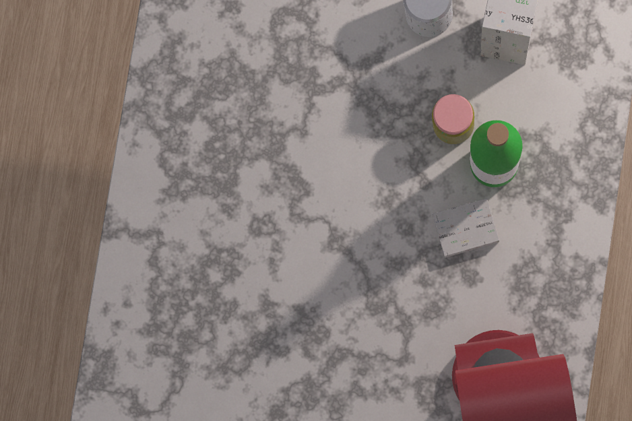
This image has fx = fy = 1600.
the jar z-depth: 7.9 feet
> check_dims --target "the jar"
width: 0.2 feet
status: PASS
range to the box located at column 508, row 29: 7.3 feet
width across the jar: 0.2 feet
